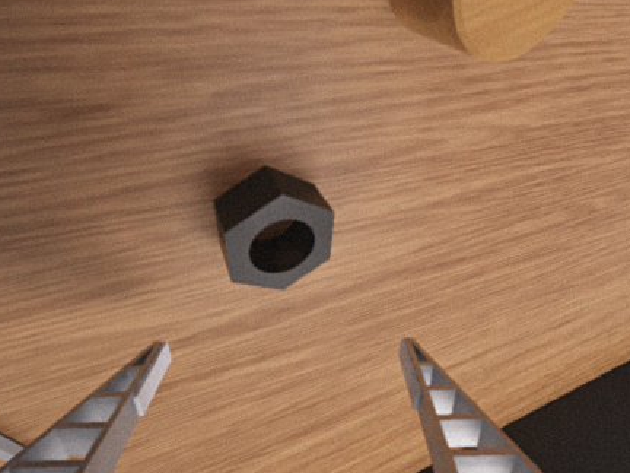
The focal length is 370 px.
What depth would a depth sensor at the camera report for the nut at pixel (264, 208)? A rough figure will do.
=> About 10cm
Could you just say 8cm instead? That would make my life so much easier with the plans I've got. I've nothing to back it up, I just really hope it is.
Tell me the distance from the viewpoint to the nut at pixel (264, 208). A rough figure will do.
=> About 10cm
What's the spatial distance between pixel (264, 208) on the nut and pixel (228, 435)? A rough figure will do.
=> About 16cm
